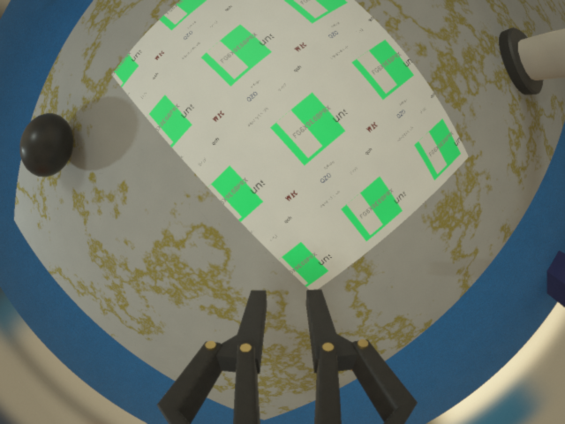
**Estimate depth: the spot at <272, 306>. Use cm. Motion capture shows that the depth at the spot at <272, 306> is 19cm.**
19 centimeters

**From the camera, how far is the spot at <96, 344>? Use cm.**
around 126.9 centimeters

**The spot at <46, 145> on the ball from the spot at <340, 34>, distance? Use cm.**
around 24.6 centimeters

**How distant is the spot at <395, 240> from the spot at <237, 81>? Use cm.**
around 17.3 centimeters

